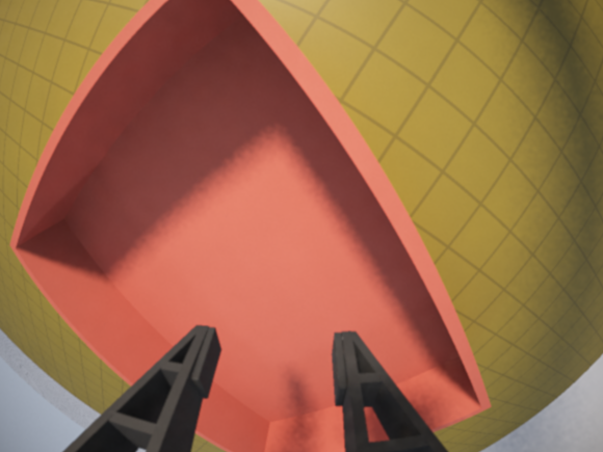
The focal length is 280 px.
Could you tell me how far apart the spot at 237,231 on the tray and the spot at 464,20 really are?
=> ~15.3cm
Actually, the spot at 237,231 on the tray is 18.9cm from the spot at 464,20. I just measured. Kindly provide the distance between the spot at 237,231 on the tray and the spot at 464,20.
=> 18.9cm
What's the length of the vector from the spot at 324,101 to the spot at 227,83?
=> ~8cm
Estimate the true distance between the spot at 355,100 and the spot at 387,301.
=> ~13cm
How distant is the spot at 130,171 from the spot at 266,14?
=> ~13.8cm
